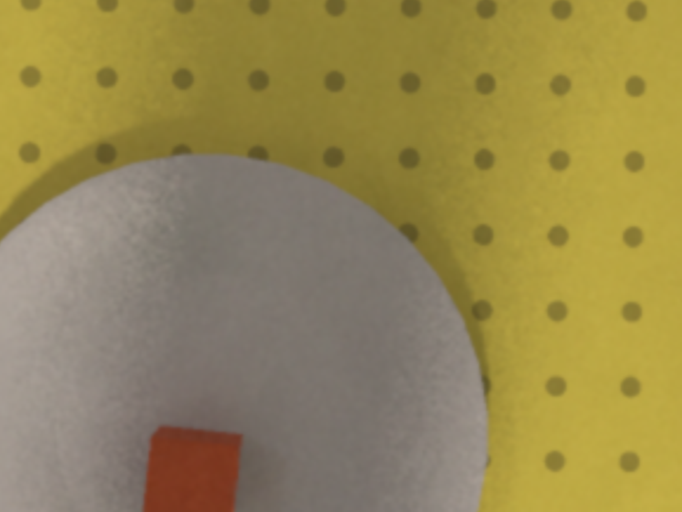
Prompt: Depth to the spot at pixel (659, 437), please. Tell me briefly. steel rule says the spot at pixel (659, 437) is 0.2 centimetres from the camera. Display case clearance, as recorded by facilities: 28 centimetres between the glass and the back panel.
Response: About 44.7 centimetres, going by the photo. Is 0.2 centimetres a typo?

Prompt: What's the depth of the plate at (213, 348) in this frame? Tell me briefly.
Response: Its depth is about 43.7 centimetres.

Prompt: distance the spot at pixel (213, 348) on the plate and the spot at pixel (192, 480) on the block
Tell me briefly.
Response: It's about 5.7 centimetres.

